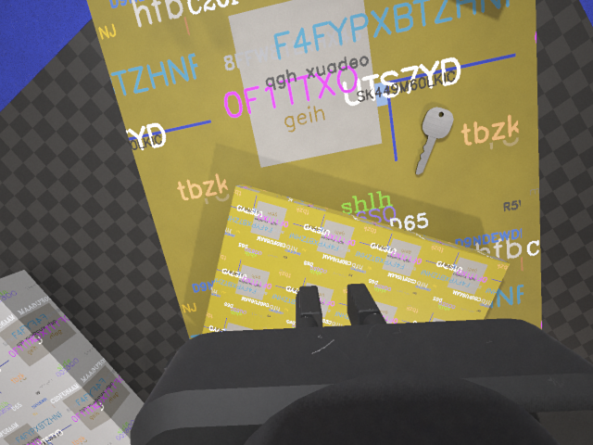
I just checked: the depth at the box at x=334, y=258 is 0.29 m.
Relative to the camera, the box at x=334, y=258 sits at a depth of 0.29 m.
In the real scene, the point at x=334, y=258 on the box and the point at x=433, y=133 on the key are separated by 0.165 m, point to point.
